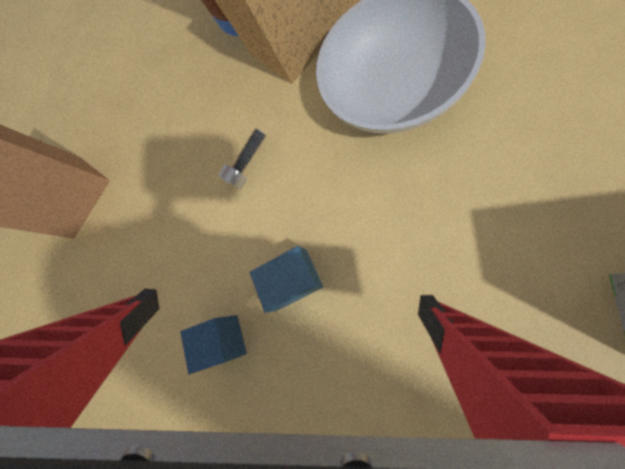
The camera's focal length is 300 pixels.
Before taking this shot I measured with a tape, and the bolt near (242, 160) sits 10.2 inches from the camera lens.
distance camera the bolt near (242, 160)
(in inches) 10.2 inches
